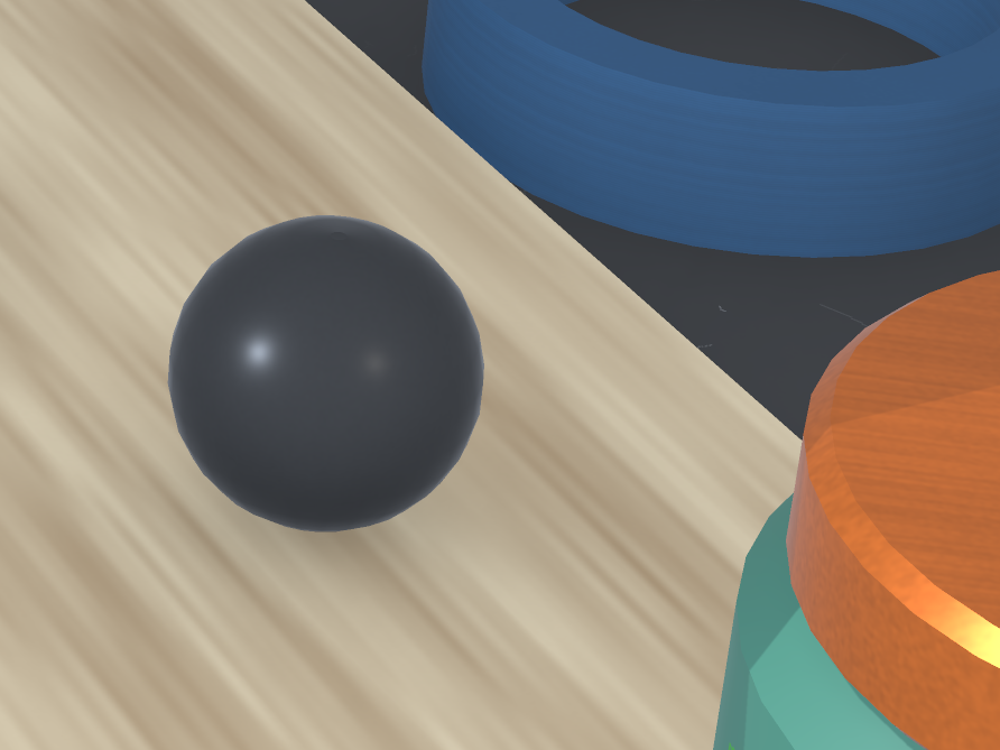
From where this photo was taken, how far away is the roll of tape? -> around 549 millimetres
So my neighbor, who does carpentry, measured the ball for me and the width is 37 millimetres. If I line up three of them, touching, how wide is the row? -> 111 millimetres
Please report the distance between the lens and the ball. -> around 453 millimetres
